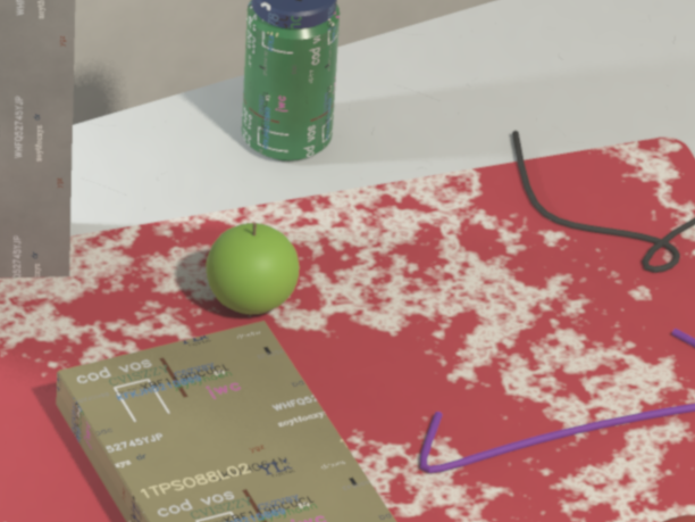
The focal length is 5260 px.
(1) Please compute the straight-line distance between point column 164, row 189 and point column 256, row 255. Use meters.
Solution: 0.16
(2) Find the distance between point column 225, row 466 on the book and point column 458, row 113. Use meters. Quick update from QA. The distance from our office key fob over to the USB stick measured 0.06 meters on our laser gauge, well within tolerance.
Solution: 0.46
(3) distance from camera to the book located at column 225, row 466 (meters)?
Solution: 3.46
